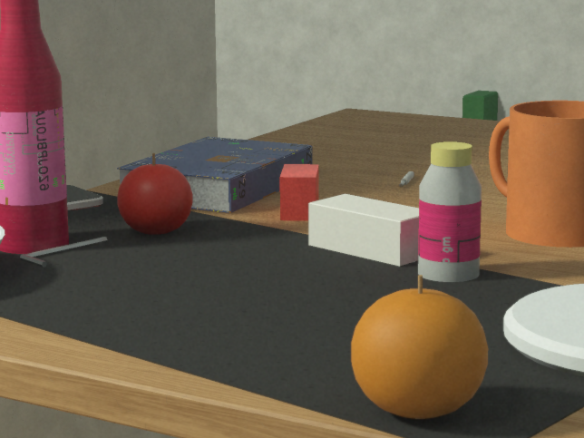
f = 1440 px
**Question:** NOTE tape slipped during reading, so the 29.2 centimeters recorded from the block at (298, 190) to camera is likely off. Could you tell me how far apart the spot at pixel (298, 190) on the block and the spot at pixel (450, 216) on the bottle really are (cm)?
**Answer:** 22.8 centimeters.

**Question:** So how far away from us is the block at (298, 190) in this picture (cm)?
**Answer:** 125.8 centimeters.

